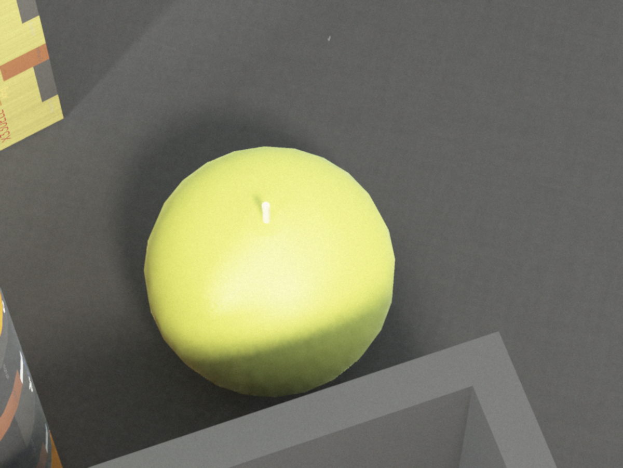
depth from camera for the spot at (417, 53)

0.771 m.

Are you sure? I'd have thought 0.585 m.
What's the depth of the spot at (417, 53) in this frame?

0.771 m.

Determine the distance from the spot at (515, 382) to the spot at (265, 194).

0.119 m.

